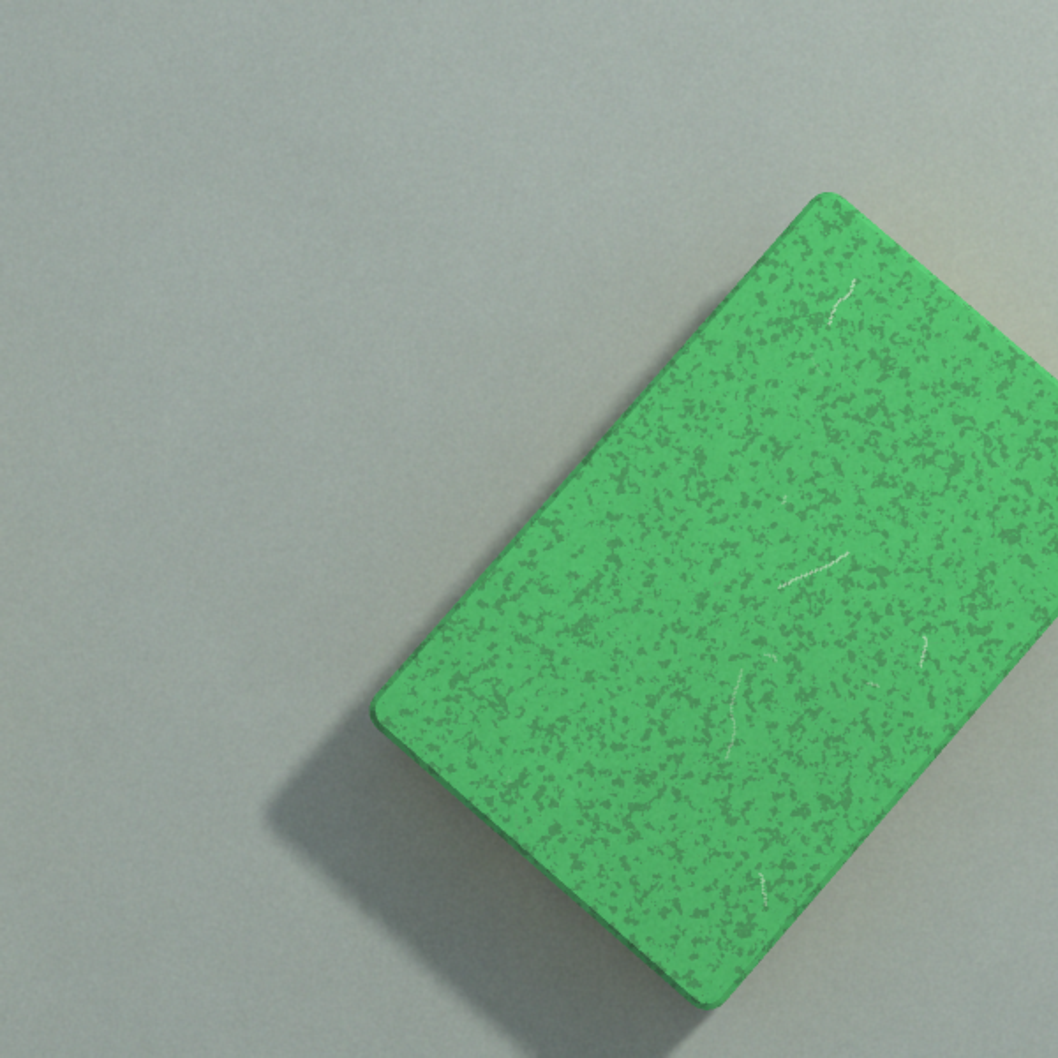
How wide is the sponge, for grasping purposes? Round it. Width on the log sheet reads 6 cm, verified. 6 cm.
